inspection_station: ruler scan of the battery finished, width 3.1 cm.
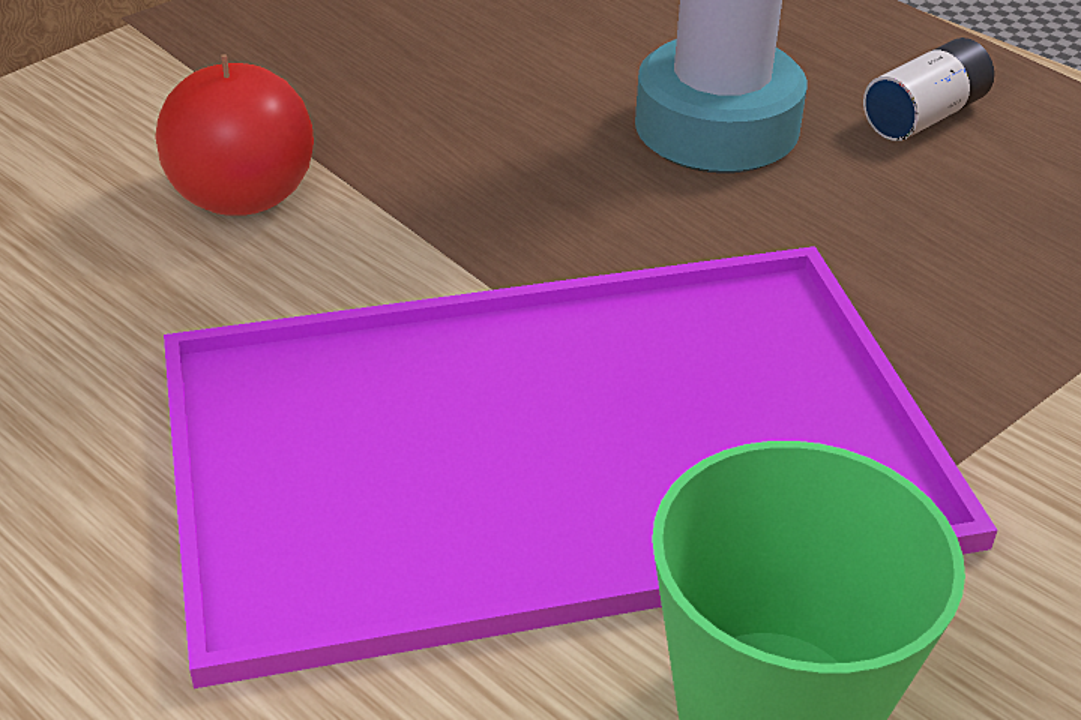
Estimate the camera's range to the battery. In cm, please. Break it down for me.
Physical size ≈ 3.1 cm, as given
Endpoints: (914, 59), (943, 117)
Size in the image = √((943 - 914)² + (117 - 59)²) = 65 px
Focal length ≈ 1470 px
Distance from the camera = focal length · physical size / size in the image = 1470 · 3.1 / 65 = 70.1 cm
